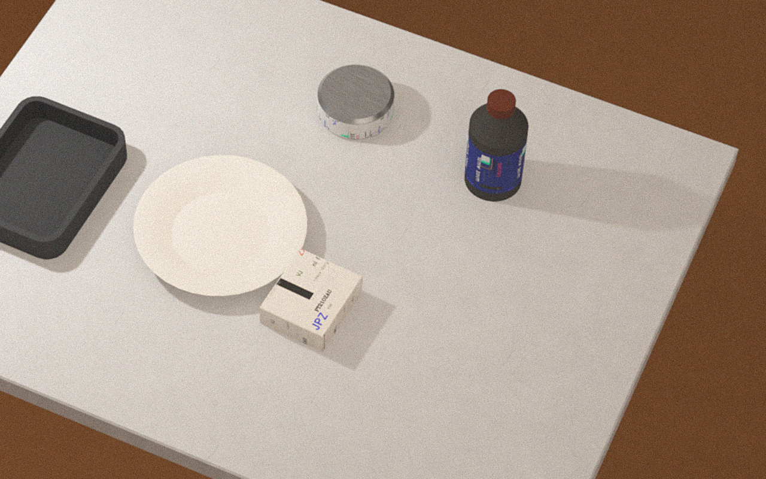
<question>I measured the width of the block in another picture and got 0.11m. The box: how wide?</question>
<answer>0.08m</answer>
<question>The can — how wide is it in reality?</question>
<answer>Close to 0.08m.</answer>
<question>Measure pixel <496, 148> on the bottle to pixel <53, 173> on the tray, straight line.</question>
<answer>My estimate is 0.48m.</answer>
